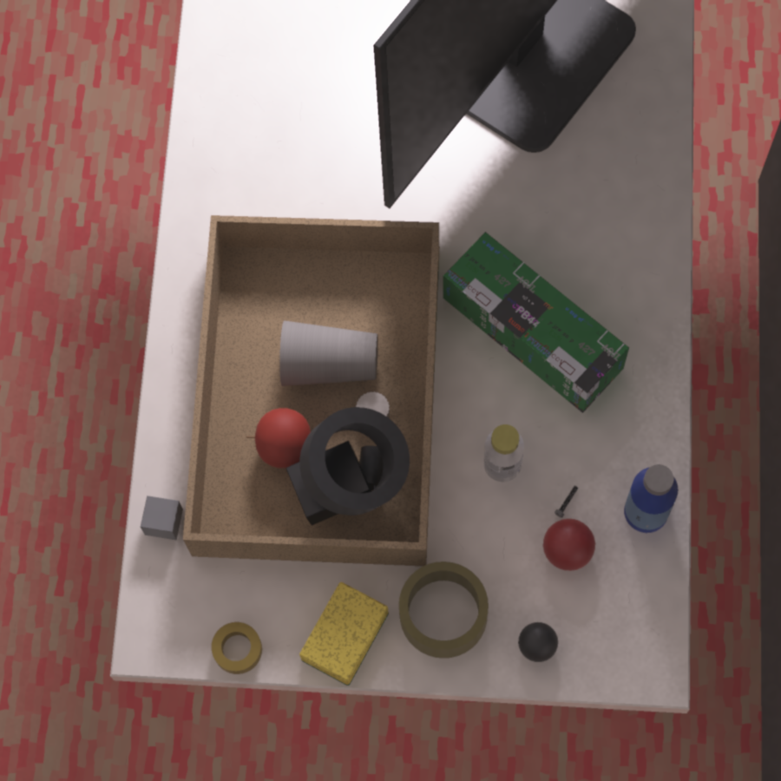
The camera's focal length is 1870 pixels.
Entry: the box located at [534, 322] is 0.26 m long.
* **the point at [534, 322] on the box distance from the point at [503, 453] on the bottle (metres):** 0.19
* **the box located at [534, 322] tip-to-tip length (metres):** 0.26
